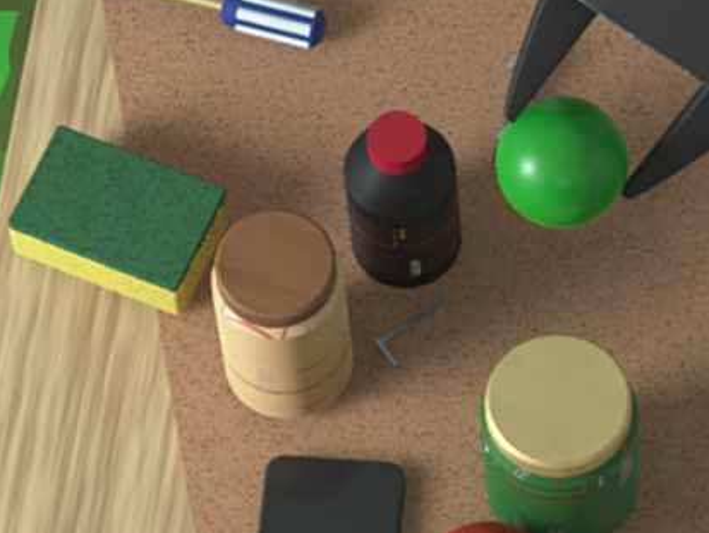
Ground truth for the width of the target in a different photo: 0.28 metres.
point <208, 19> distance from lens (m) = 3.14
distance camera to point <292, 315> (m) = 2.93
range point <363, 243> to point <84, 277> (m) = 0.15
